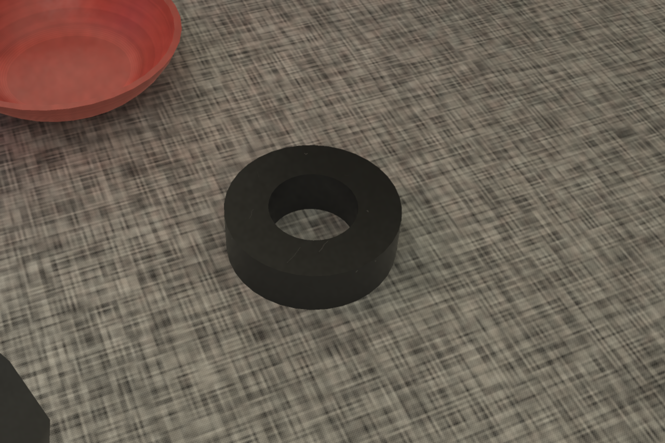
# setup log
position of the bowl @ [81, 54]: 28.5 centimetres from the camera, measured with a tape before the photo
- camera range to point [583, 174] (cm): 26.3
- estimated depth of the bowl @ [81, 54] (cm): 28.5
